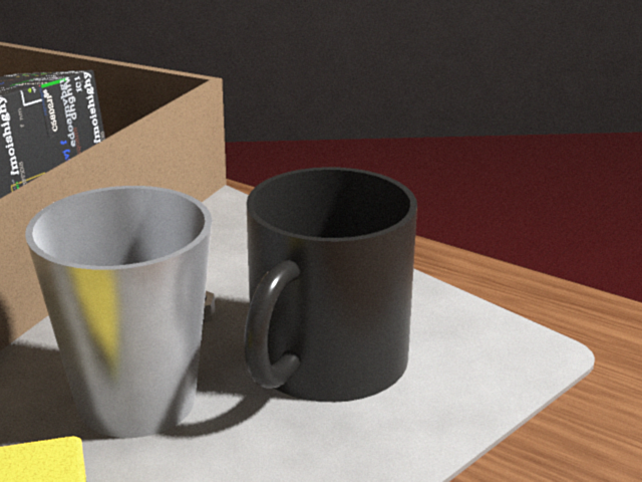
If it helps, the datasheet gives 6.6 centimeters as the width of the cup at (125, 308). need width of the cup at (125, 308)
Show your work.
Real size ≈ 6.6 cm, as given
So the width is 6.6 cm.
